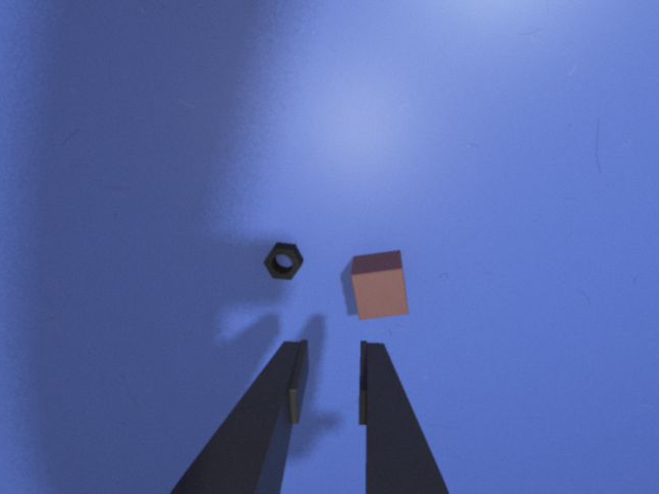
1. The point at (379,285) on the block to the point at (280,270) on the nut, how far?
0.063 m
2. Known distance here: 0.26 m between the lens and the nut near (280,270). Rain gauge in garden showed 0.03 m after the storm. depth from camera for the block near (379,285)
0.232 m
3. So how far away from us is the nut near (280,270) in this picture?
0.26 m
